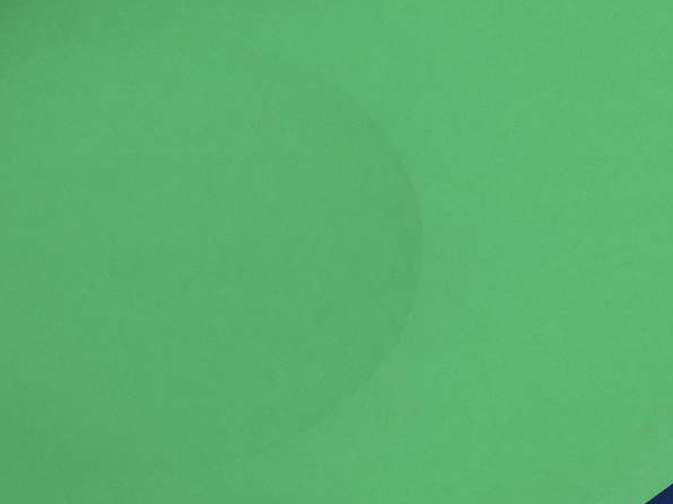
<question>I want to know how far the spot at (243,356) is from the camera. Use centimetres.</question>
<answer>Roughly 37.1 cm.</answer>
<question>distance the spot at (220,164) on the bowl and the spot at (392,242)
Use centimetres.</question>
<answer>Roughly 2.8 cm.</answer>
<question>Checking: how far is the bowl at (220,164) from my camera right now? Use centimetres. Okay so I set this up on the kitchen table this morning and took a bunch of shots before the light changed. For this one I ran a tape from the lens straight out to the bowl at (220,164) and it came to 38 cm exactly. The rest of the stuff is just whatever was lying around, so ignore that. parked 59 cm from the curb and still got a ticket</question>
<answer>38 cm.</answer>
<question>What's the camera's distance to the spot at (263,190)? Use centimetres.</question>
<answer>Roughly 37.7 cm.</answer>
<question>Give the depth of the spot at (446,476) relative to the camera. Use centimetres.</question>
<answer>Roughly 34.4 cm.</answer>
